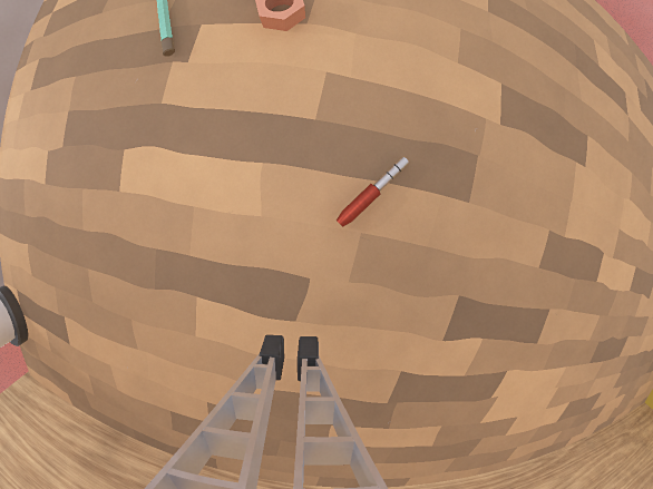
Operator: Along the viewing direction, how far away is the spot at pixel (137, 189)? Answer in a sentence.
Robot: I'd say 17.6 centimetres.
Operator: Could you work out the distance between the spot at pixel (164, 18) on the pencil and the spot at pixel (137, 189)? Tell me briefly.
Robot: Approximately 14.6 centimetres.
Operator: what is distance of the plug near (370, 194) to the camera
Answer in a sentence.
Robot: The depth is 17.3 centimetres.
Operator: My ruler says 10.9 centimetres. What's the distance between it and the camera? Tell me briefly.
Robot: 10.9 centimetres.
